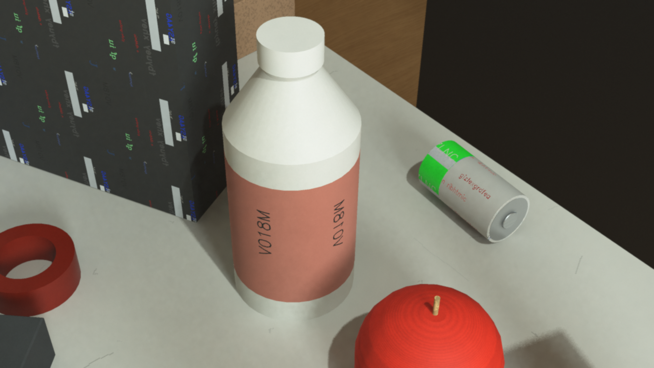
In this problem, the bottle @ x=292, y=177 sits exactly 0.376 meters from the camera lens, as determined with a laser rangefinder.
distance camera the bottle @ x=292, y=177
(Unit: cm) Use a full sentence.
Along the camera's viewing axis, the bottle @ x=292, y=177 is 37.6 cm out.
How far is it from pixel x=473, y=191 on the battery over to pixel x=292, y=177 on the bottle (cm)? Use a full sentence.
The 3D distance between pixel x=473, y=191 on the battery and pixel x=292, y=177 on the bottle comes to 13.8 cm.
